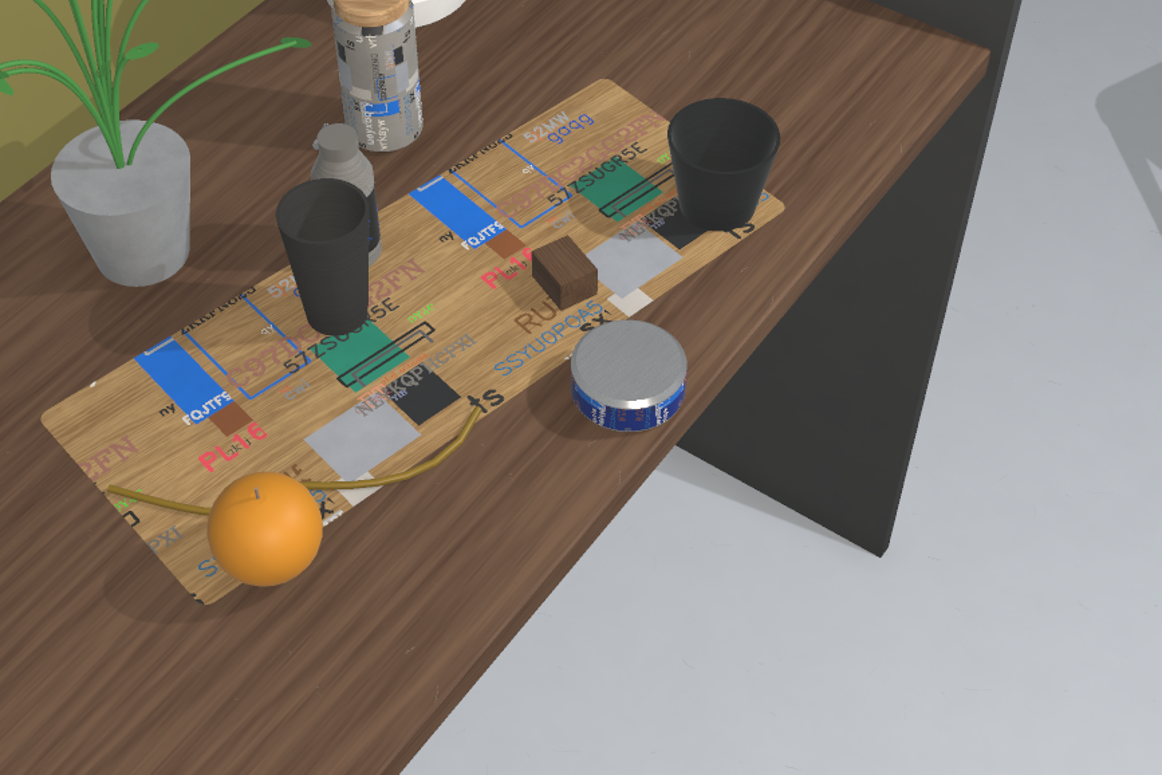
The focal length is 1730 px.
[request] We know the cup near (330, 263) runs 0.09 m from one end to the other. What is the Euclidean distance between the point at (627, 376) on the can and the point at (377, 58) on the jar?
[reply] 0.26 m.
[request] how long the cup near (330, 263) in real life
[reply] 0.09 m.
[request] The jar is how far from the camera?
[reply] 1.04 m.
